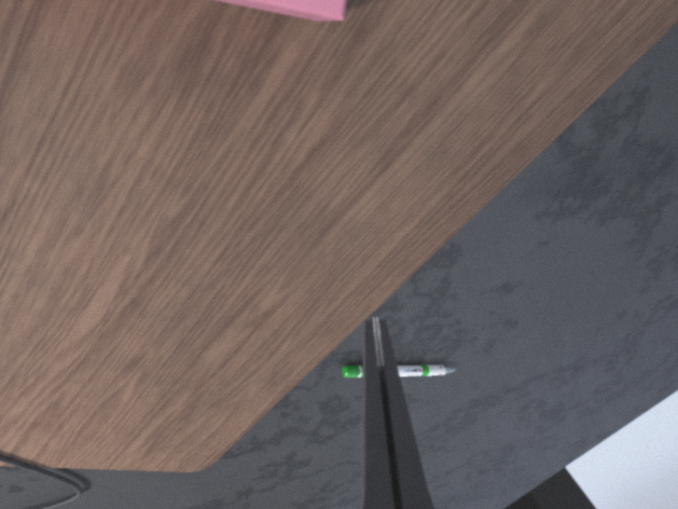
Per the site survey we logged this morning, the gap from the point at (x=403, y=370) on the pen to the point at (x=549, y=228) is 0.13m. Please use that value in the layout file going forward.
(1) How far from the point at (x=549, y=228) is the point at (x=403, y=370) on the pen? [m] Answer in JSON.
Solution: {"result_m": 0.13}
